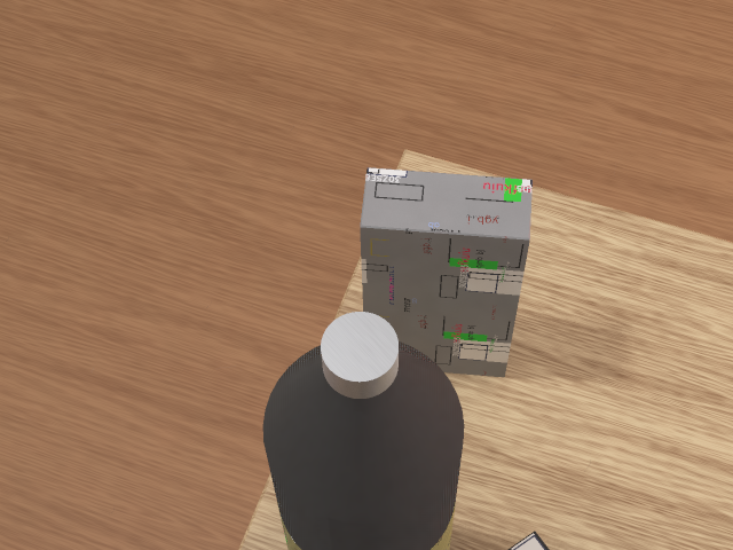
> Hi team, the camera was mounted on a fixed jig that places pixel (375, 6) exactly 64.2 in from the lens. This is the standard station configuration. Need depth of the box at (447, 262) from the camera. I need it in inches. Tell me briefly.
The camera is 21.2 in from the box at (447, 262).
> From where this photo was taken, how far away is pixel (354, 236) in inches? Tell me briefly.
Depth: 57.6 in.
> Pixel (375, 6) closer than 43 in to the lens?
No.
